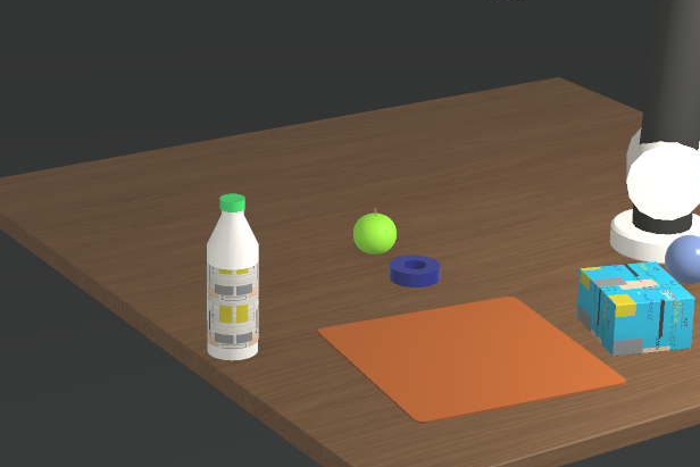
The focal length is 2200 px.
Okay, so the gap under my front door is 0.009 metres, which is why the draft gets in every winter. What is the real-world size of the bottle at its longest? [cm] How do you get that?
Distance from the camera ≈ 265.4 cm
Endpoints: (232, 194), (232, 359)
Size in the image = 359 − 194 = 165 px
Actual size = distance from the camera × size in the image ÷ focal length = 265.4 × 165 ÷ 2200 = 19.9 cm
